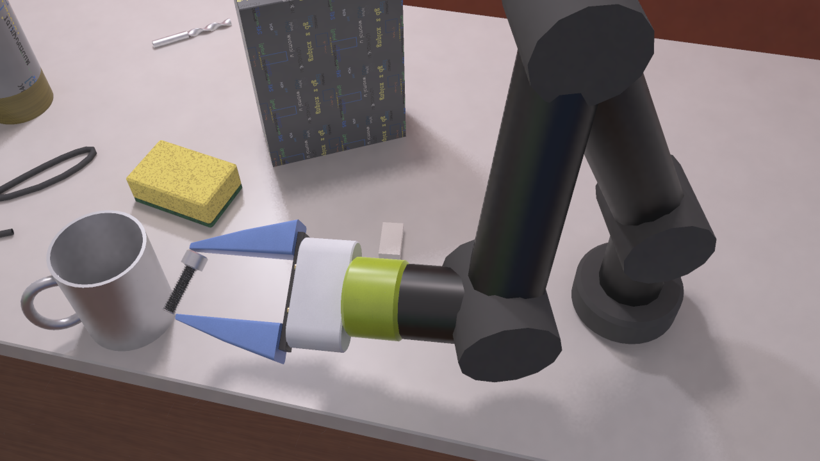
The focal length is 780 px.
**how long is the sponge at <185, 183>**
About 10.4 centimetres, I think.

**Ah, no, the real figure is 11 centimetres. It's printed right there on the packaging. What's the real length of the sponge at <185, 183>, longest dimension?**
The answer is 11 centimetres.

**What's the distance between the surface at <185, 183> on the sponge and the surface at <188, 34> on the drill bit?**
It comes to 30.9 centimetres.

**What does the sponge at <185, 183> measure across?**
7.5 centimetres wide.

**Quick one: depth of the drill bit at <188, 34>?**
105.5 centimetres.

